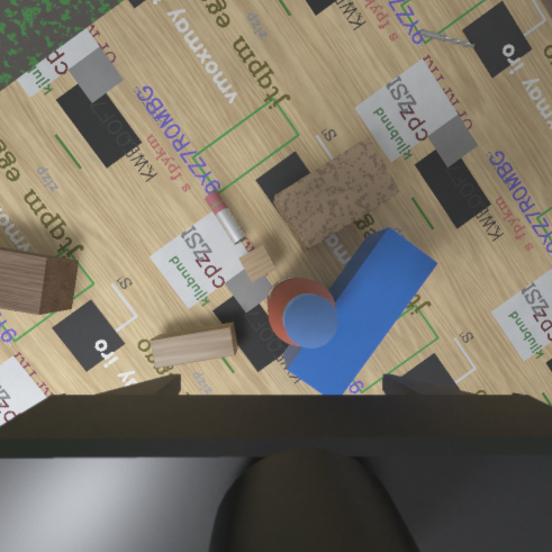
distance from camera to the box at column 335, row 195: 25 cm
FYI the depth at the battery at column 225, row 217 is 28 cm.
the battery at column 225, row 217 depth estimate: 28 cm
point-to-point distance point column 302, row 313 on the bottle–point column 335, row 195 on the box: 15 cm
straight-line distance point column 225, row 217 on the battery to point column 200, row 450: 24 cm
